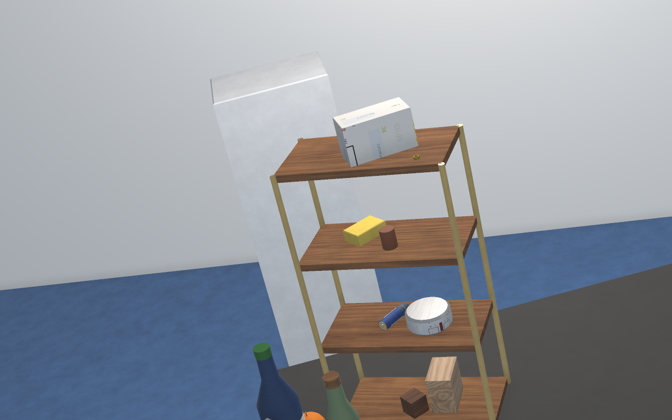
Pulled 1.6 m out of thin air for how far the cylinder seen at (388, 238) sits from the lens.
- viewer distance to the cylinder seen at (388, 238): 2 m
